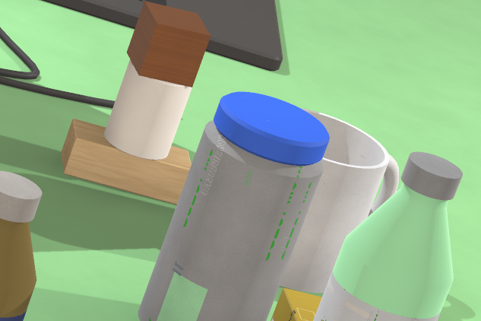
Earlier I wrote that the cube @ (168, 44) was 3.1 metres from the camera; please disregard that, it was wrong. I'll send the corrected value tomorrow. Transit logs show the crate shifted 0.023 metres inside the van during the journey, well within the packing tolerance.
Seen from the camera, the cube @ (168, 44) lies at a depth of 1.9 metres.
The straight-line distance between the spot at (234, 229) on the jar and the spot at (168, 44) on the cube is 0.2 metres.
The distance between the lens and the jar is 1.7 metres.
